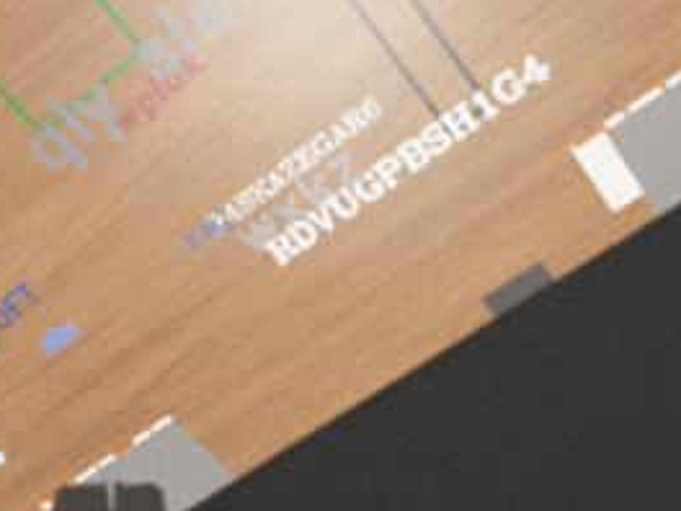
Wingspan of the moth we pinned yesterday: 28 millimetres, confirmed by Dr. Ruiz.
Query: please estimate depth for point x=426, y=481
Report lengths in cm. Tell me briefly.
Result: I'd estimate 155.6 centimetres.
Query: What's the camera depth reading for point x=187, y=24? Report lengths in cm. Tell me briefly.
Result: I'd estimate 27.5 centimetres.
